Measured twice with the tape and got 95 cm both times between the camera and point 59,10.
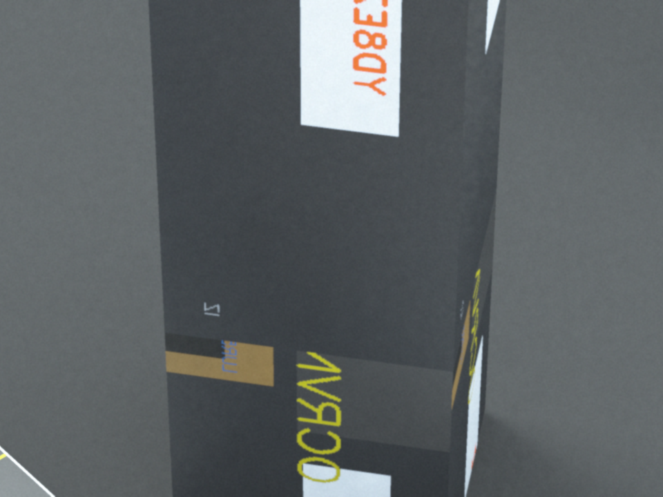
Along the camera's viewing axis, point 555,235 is 87 cm out.
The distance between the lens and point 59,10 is 95 cm.
